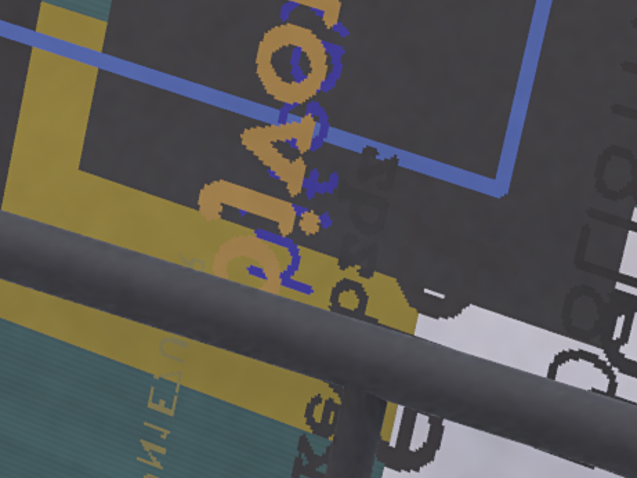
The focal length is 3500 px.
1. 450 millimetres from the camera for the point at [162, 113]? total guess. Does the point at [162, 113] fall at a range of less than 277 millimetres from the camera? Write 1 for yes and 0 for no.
0
